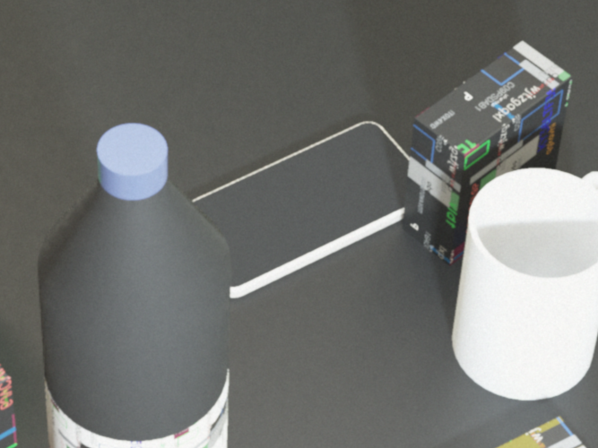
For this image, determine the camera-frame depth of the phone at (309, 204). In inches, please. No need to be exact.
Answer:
56 in
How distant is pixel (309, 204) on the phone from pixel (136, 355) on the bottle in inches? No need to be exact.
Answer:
14 in
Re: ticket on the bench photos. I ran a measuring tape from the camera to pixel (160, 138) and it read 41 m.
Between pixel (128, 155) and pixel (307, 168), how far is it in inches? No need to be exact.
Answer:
16 in
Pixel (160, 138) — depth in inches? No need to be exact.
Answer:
About 41 in, going by the photo. Is 41 m a typo?
